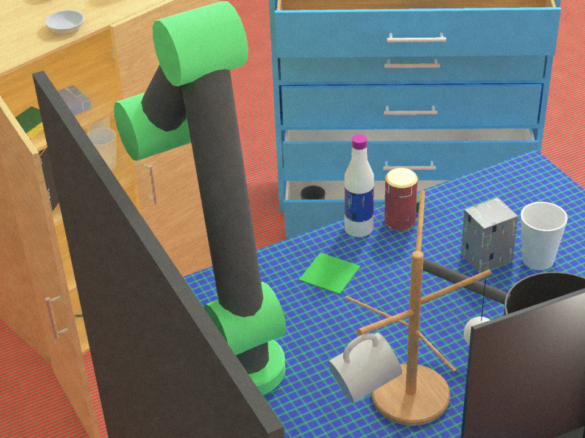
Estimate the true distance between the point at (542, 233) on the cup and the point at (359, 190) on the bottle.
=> About 37 centimetres.
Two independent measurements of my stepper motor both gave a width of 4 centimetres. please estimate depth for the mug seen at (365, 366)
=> About 181 centimetres.
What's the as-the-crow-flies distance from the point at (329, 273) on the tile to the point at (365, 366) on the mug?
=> About 49 centimetres.
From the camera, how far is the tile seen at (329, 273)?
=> About 229 centimetres.
